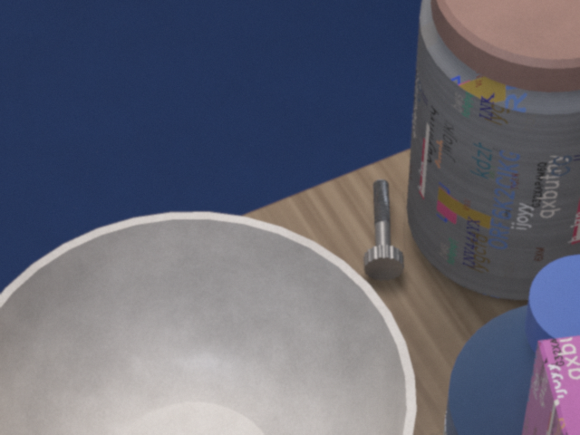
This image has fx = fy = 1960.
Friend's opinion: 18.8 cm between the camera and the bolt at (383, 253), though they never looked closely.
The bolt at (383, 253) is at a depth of 69.7 cm.
